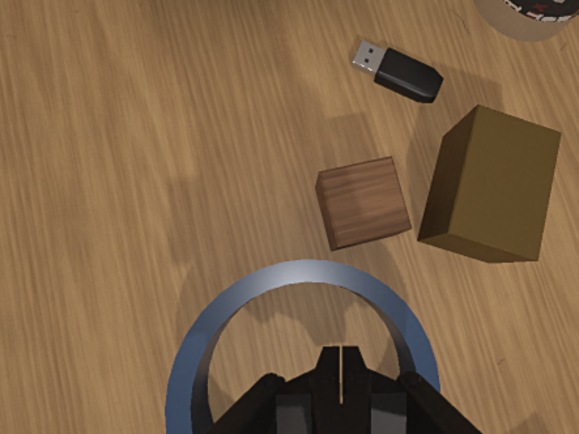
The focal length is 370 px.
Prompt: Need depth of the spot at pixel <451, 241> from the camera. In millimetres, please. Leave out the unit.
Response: 133

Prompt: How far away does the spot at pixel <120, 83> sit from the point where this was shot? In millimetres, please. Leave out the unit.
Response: 168

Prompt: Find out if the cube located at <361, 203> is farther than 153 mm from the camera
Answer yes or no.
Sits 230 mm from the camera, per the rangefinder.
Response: yes

